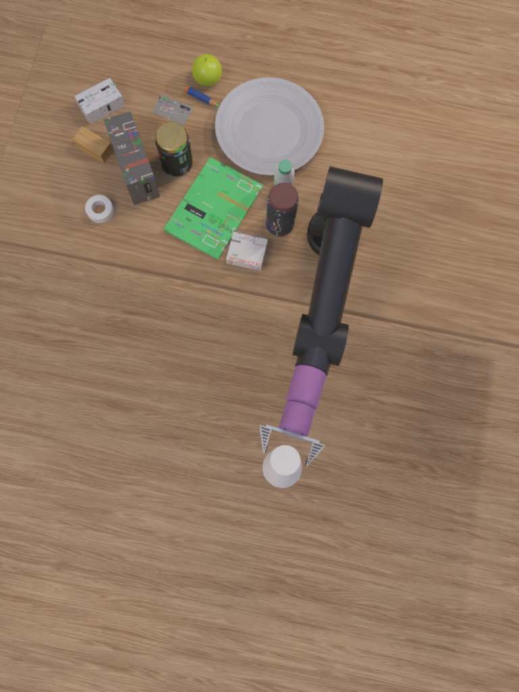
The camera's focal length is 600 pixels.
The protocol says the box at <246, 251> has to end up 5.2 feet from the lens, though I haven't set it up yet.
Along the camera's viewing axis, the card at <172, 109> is 4.8 feet out.
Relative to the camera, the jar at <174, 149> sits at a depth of 4.3 feet.
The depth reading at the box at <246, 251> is 4.4 feet.
